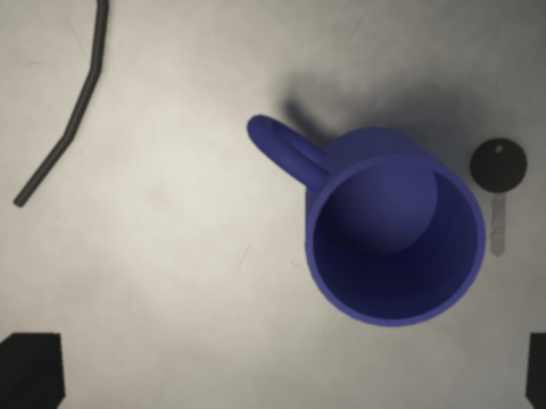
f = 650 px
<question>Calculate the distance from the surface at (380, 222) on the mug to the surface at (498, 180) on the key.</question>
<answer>6 centimeters.</answer>
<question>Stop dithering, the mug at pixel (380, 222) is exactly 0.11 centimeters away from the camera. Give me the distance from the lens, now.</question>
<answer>I think there's been a mix-up: it looks like 31.4 centimeters, not 0.11 centimeters.</answer>
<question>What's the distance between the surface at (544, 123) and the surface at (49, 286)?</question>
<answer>25.8 centimeters.</answer>
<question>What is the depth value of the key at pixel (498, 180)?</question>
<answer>30.7 centimeters.</answer>
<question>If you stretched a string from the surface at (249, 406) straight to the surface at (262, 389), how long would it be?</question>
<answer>1.2 centimeters.</answer>
